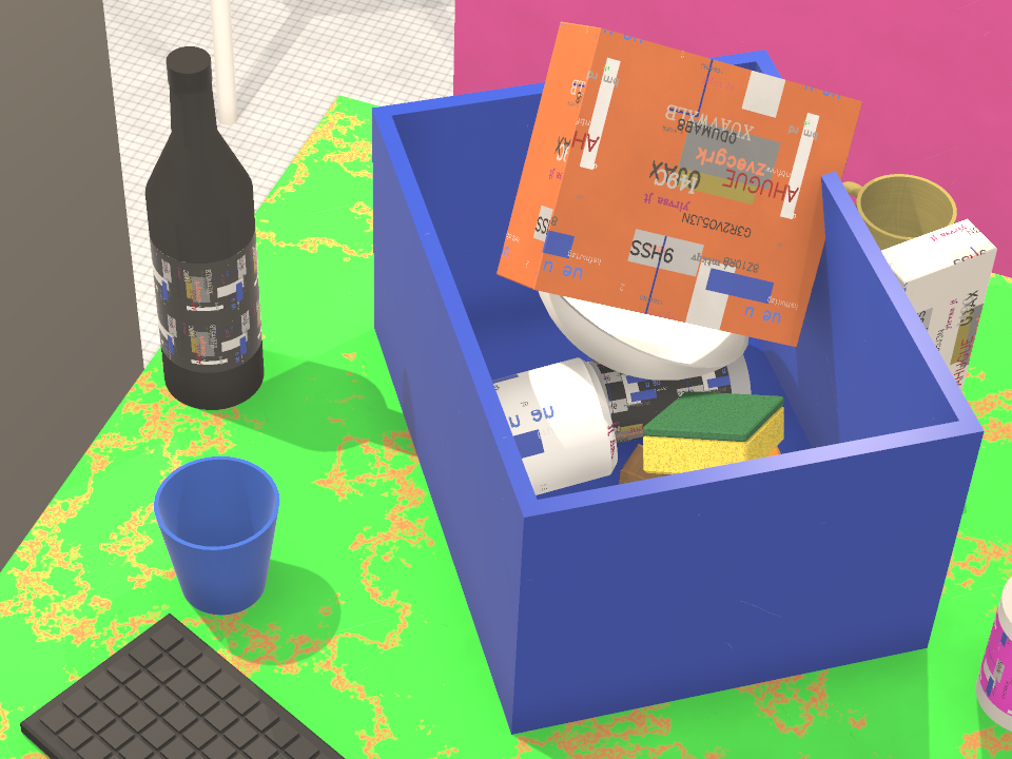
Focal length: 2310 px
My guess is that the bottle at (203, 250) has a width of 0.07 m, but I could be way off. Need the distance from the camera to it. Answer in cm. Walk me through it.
Physical size ≈ 7.4 cm
Opposite edges: (148, 231), (254, 224)
Size in pixels = √((254 - 148)² + (231 - 224)²) = 106 px
Depth = focal length · physical size / size in pixels = 2310 · 7.4 / 106 = 161.3 cm
